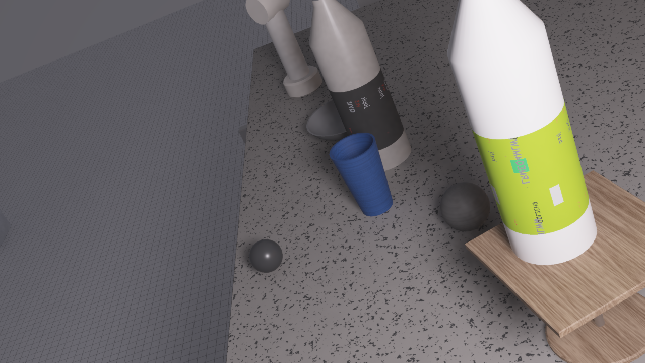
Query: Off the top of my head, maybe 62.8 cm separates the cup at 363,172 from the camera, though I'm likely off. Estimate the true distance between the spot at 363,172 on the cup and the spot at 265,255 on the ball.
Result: about 18.5 cm
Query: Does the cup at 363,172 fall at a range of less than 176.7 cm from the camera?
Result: yes
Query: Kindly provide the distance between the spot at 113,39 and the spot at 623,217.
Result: about 543.7 cm
